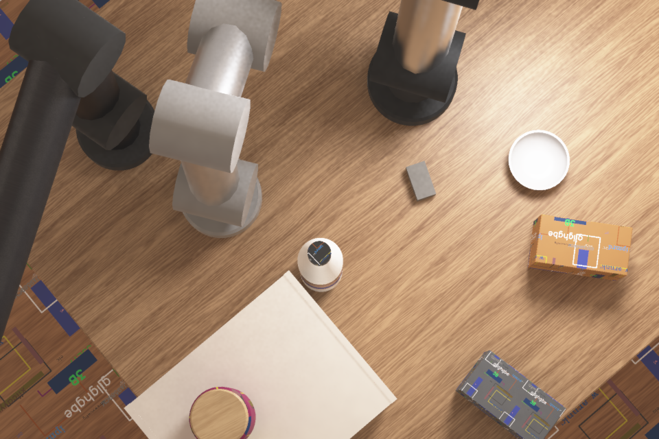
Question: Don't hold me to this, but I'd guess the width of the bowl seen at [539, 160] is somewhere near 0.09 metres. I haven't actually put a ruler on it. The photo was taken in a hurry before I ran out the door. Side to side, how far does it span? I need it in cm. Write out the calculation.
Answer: Distance from the camera ≈ 197.3 cm
Opposite edges: (509, 160), (569, 160)
Size in pixels = 569 − 509 = 60 px
Focal length ≈ 1390 px
Real size = distance from the camera × size in pixels ÷ focal length = 197.3 × 60 ÷ 1390 = 8.5 cm
